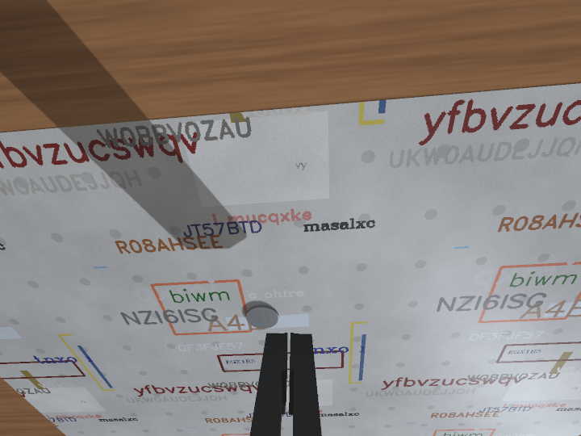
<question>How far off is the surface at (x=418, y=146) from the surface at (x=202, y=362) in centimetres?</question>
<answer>18.7</answer>
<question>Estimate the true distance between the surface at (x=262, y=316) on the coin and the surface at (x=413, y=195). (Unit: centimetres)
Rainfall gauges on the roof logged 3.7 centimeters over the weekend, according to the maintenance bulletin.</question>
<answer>10.5</answer>
